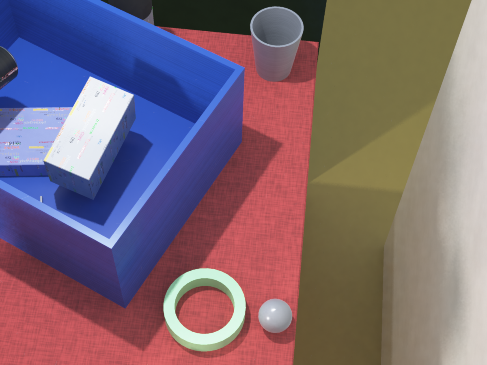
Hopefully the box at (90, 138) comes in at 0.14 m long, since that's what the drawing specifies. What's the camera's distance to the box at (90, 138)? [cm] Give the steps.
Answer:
Physical size ≈ 15.1 cm
Edges: (64, 187), (116, 87)
Apparent size = √((116 - 64)² + (187 - 87)²) = 113 px
Focal length ≈ 870 px
Distance = focal length × physical size / apparent size = 870 × 15.1 / 113 = 116.3 cm
